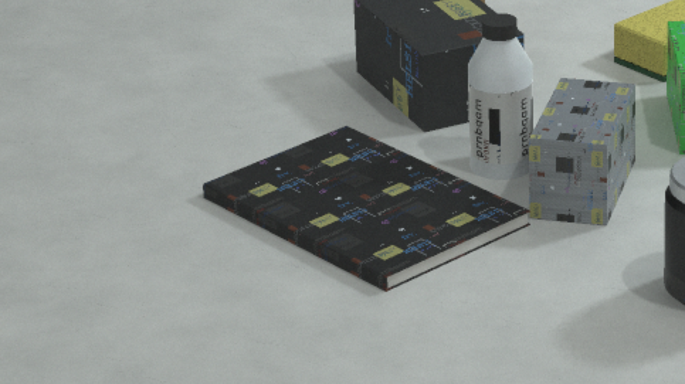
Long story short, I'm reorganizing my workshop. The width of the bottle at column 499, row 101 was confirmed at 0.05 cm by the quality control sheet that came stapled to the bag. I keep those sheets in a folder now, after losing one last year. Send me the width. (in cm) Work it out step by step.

0.05 cm can't be right, so I'll go by the picture.
Depth ≈ 224.4 cm
Edges: (468, 96), (532, 96)
Apparent span = 532 - 468 = 64 px
Focal length ≈ 2650 px
True span = depth * apparent span / focal length = 224.4 * 64 / 2650 = 5.4 cm
